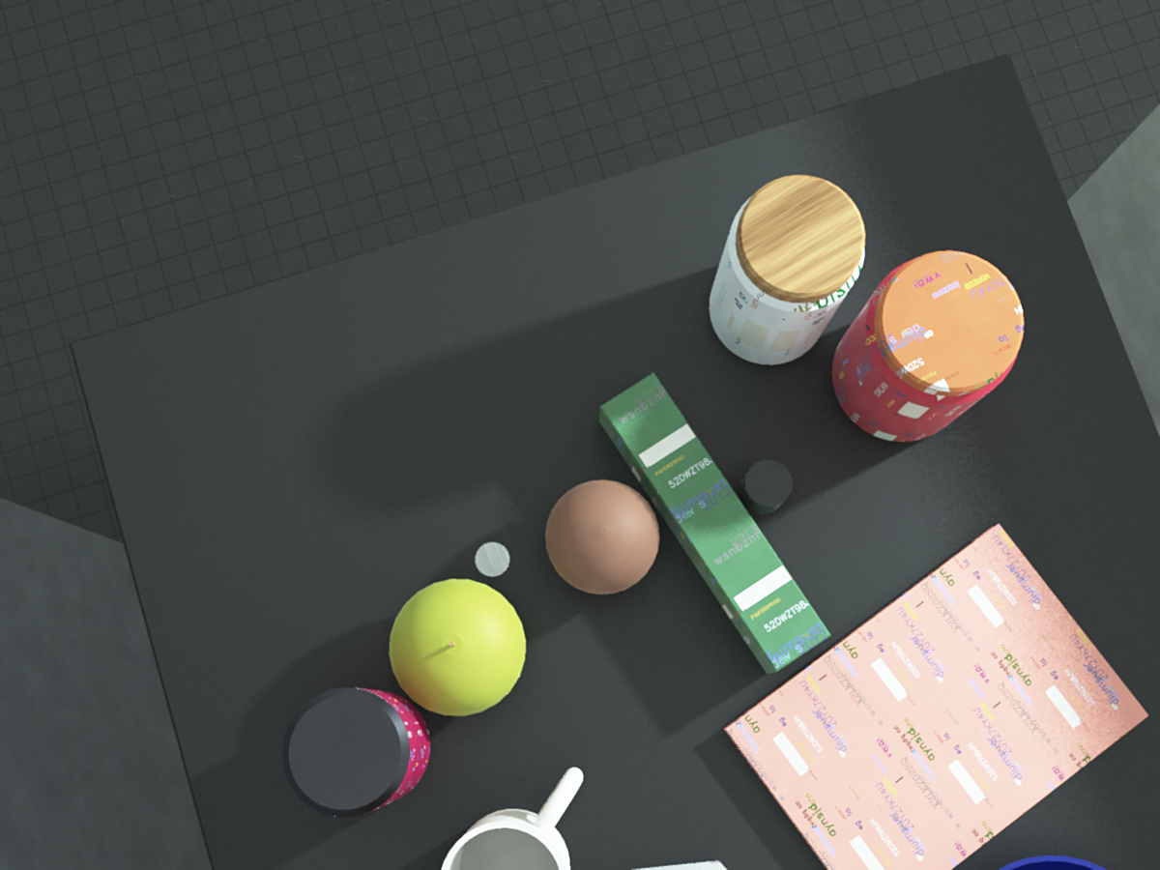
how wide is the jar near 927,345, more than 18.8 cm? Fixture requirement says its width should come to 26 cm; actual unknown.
No.
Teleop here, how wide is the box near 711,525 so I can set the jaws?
4.1 cm.
